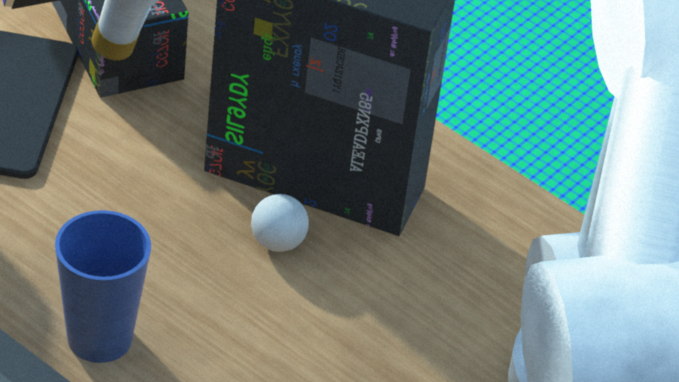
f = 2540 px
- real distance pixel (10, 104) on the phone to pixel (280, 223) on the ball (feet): 0.8
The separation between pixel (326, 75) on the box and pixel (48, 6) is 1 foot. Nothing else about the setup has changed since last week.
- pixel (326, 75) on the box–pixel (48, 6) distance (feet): 1
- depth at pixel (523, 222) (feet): 5.9
